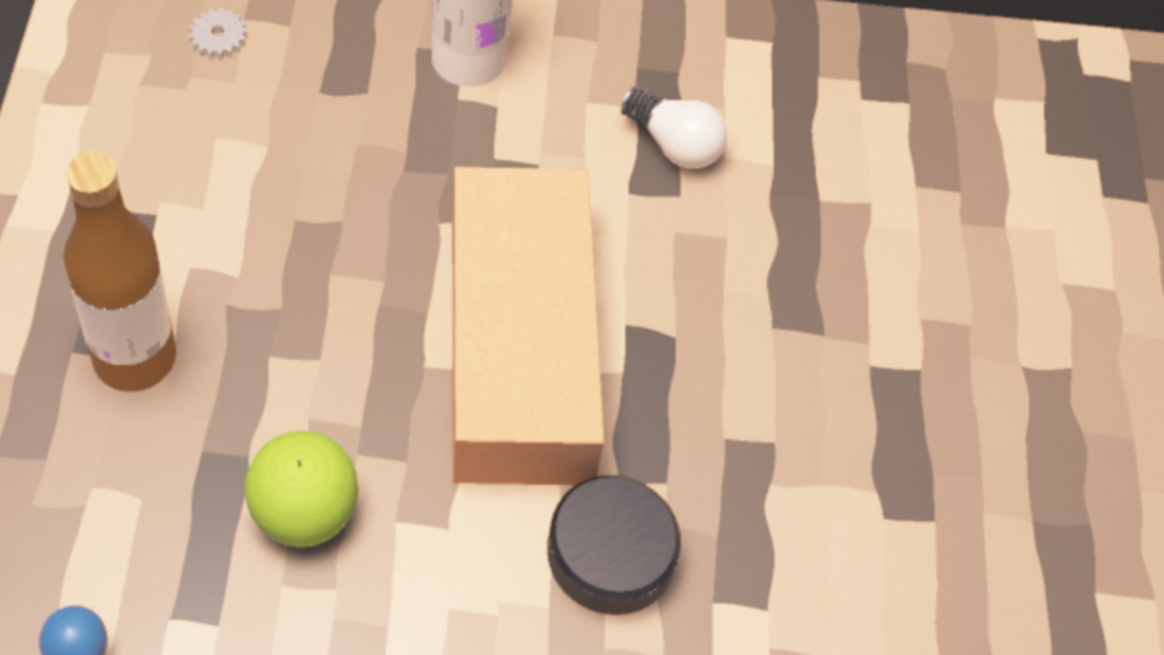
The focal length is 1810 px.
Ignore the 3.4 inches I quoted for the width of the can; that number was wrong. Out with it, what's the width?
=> Approximately 3.2 inches
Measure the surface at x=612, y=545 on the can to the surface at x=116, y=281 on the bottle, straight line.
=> Approximately 14.2 inches
